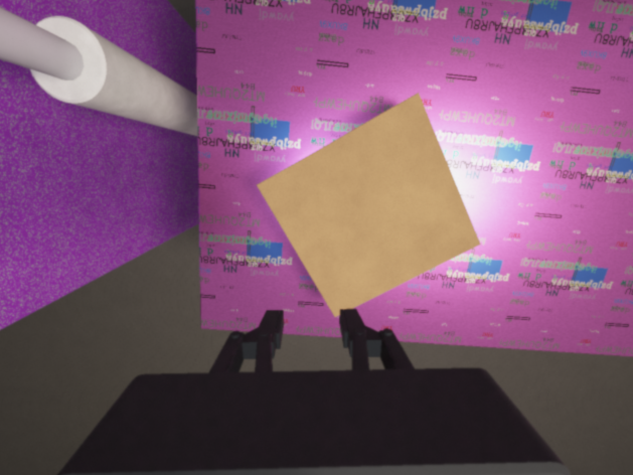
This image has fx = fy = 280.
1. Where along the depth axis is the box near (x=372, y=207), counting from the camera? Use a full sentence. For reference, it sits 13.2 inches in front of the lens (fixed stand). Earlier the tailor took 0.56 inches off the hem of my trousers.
The box near (x=372, y=207) sits 13.2 inches from the camera.
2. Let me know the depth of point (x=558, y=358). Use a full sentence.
The z-distance from the camera to point (x=558, y=358) is 57 inches.
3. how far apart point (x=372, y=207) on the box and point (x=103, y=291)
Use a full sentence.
The 3D distance between point (x=372, y=207) on the box and point (x=103, y=291) comes to 57.1 inches.
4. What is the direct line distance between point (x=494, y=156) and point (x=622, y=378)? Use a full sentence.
Taking depth into account, point (x=494, y=156) and point (x=622, y=378) are 77 inches apart.
